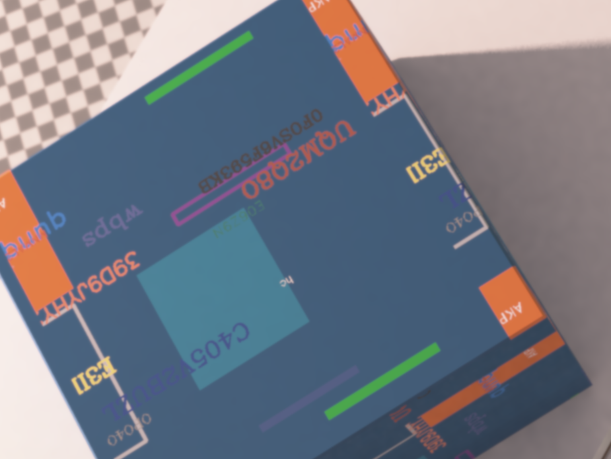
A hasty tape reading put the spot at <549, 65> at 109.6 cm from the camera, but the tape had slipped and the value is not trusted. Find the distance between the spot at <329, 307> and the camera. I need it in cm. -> approximately 80.4 cm
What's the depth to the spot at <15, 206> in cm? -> approximately 84.2 cm
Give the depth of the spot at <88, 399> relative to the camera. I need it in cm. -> approximately 81.6 cm
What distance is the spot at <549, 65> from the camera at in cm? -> approximately 89.4 cm
